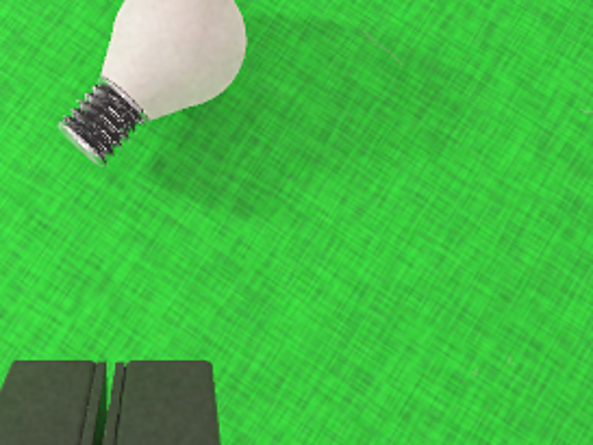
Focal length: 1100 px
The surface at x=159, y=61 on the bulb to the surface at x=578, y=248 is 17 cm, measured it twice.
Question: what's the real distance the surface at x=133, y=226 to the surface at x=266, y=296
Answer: 5.5 cm.

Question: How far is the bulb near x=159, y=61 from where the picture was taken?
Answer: 37.6 cm.

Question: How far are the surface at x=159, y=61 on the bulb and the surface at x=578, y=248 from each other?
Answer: 17 cm.

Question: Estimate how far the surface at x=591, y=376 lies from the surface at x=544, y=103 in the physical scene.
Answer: 10.2 cm.

